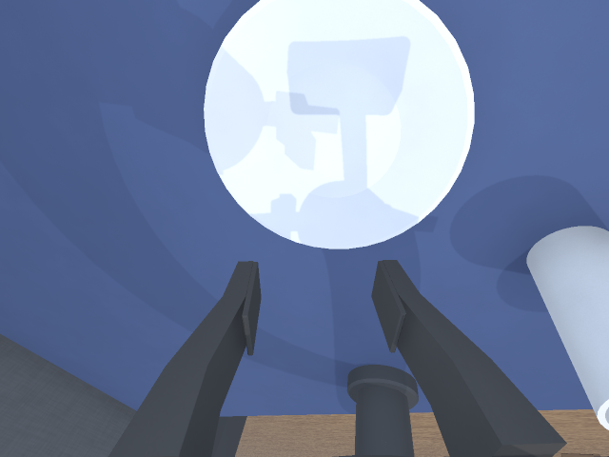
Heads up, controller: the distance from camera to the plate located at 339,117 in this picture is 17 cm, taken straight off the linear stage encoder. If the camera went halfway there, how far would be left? 8.5 cm.
